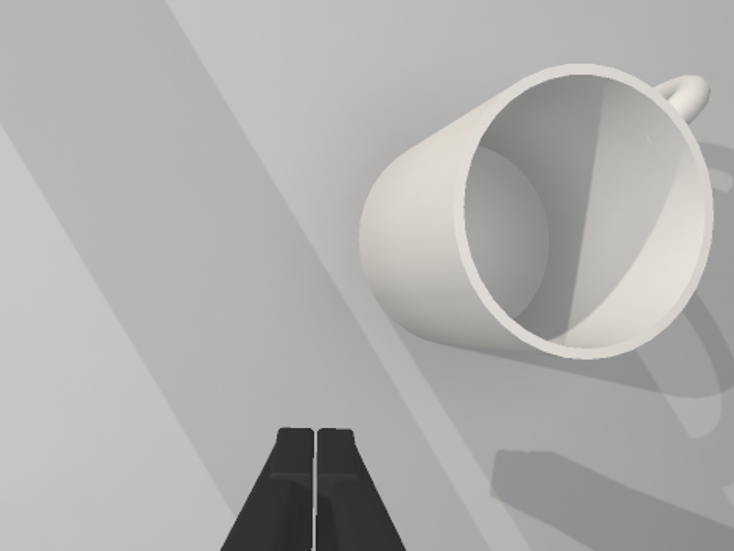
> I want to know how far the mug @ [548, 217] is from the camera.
approx. 28 cm
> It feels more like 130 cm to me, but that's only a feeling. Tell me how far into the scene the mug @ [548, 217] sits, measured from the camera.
approx. 28 cm
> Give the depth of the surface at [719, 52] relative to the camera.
approx. 31.5 cm
